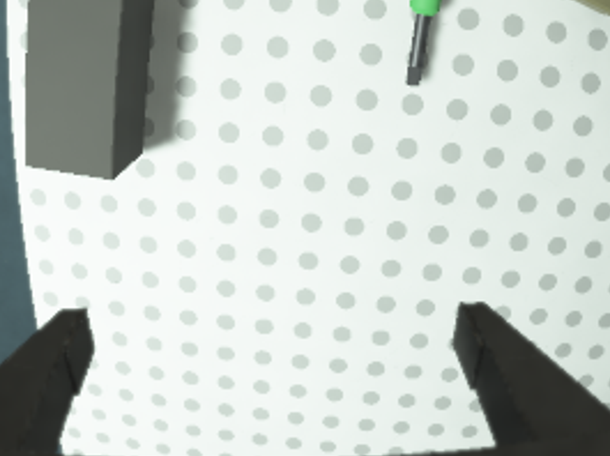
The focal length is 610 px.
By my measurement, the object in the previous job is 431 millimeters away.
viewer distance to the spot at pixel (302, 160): 334 millimeters.
